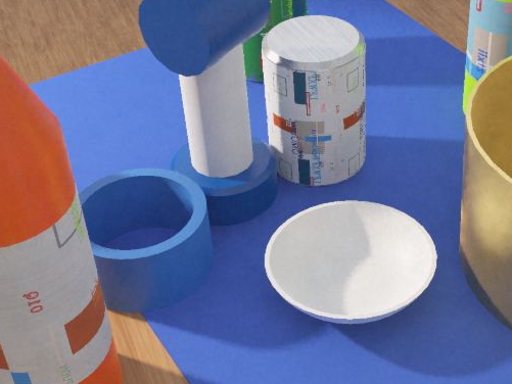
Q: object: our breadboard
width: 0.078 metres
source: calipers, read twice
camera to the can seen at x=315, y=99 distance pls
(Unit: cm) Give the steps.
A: True size ≈ 7.1 cm
Opposite edges: (266, 101), (364, 100)
Size in pixels = sqrt((364 - 266)^2 + (101 - 100)^2) = 98 px
Focal length ≈ 960 px
Depth = focal length * true size / size in pixels = 960 * 7.1 / 98 = 69.6 cm
